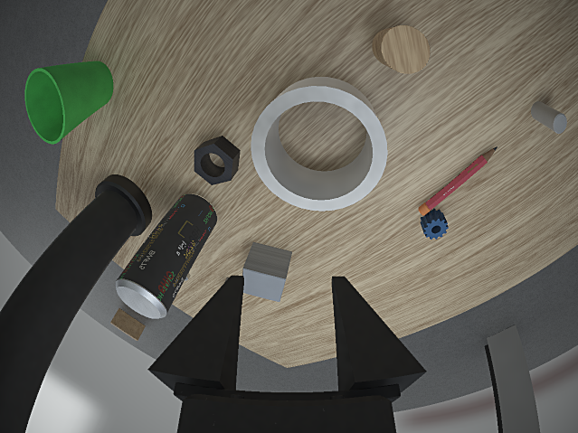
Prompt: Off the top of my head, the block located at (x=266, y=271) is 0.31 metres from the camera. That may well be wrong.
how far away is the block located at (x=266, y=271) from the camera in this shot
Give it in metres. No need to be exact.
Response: 0.28

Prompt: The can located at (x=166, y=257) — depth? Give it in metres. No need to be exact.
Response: 0.21

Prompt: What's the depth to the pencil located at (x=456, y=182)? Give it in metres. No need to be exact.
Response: 0.21

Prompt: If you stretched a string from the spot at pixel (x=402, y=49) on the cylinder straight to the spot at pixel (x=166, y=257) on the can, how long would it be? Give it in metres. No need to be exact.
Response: 0.23

